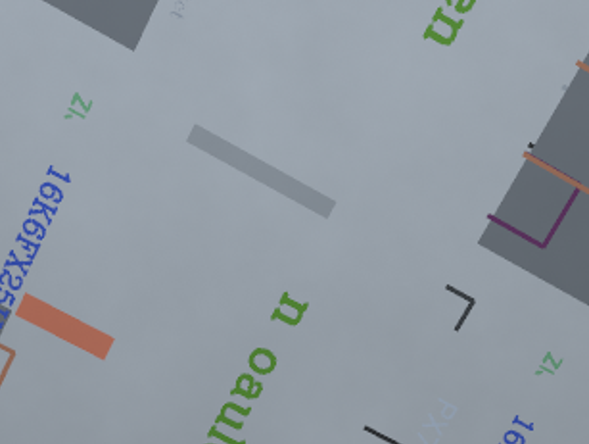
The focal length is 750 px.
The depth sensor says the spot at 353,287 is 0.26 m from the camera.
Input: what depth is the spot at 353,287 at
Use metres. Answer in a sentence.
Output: The depth of the spot at 353,287 is 0.26 m.
